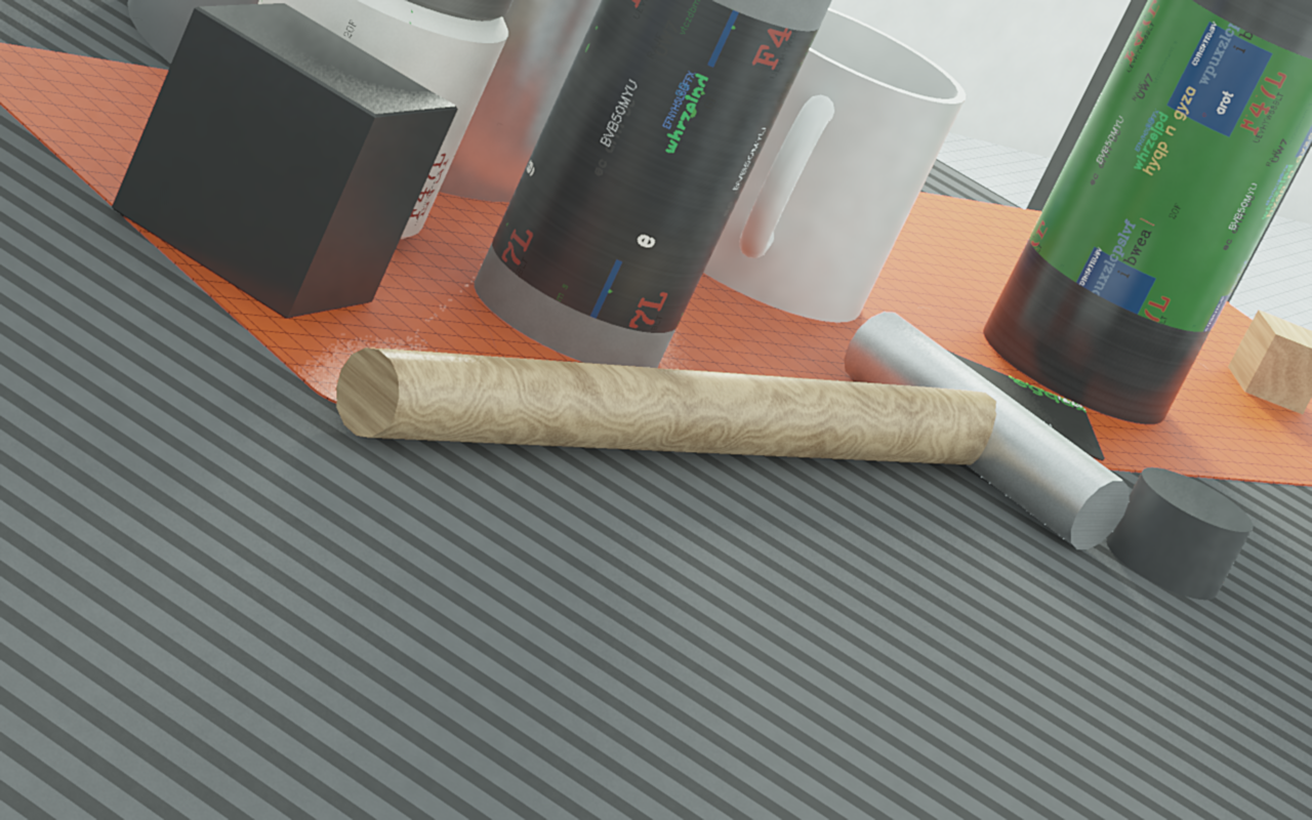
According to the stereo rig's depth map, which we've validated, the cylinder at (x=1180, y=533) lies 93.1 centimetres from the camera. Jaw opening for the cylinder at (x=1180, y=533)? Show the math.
Distance from the camera ≈ 93.1 cm (from the question)
Edges: (1127, 506), (1233, 562)
Size in the image = √((1233 − 1127)² + (562 − 506)²) = 120 px
Focal length ≈ 3790 px
True size = distance from the camera × size in the image / focal length = 93.1 × 120 / 3790 = 2.9 cm
